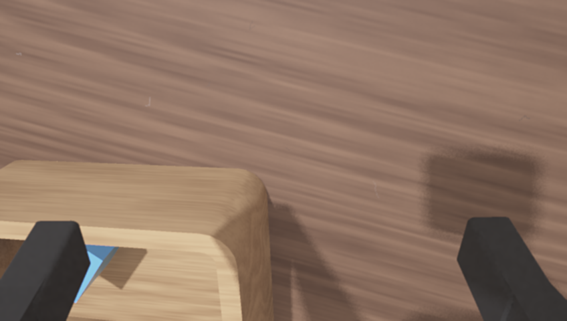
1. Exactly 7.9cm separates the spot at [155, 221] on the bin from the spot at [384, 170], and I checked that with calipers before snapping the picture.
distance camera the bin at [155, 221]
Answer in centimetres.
14.3cm
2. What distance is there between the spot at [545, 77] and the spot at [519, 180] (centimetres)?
3.5cm
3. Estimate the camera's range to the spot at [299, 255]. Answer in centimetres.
18.7cm
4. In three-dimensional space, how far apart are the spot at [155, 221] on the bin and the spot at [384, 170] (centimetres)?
7.9cm
